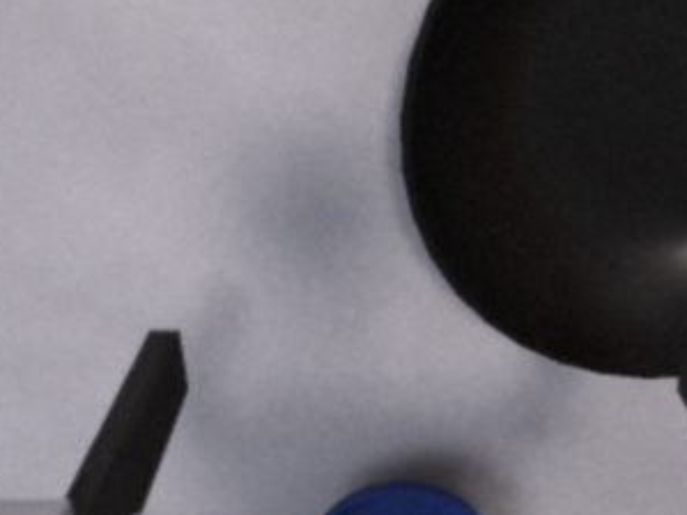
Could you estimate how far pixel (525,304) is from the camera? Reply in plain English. Roughly 256 millimetres.
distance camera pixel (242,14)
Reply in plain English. That's 241 millimetres.
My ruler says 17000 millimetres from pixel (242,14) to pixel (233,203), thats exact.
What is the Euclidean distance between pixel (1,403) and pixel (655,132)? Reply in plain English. Close to 287 millimetres.
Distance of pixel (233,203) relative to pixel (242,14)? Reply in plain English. That 17000 millimetres doesn't fit this picture. I'd estimate 68 millimetres.
